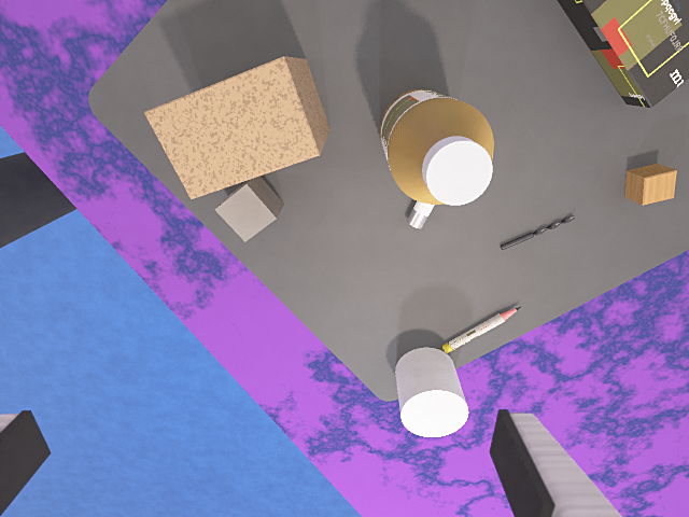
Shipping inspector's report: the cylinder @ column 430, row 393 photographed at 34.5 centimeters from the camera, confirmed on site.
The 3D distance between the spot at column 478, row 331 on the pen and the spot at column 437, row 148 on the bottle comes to 25.1 centimeters.
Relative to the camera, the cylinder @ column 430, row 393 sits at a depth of 34.5 centimeters.
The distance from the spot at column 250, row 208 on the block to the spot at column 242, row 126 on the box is 9.5 centimeters.
